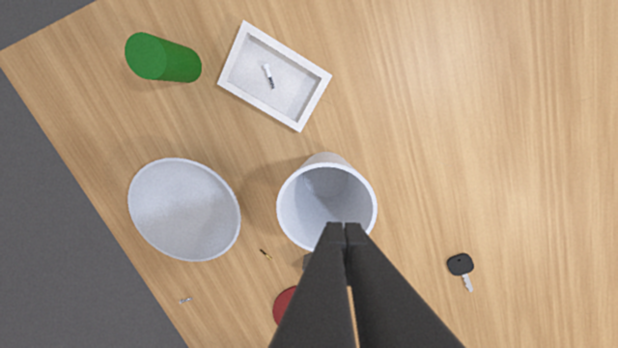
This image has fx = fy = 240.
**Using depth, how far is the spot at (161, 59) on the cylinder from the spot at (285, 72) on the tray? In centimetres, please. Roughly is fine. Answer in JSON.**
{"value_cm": 10}

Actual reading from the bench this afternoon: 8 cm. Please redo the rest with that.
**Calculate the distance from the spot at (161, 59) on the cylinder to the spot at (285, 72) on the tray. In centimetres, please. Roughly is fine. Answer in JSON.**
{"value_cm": 8}

